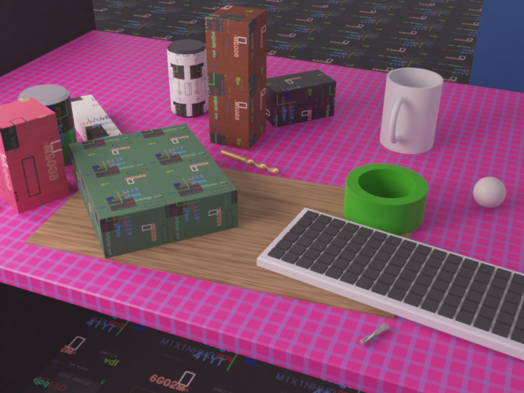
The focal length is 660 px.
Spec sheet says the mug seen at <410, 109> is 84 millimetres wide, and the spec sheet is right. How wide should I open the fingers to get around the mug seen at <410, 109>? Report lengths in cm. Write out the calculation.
Real span = 8.4 cm (from the question)
There's nothing to calculate: the width is 8.4 cm.
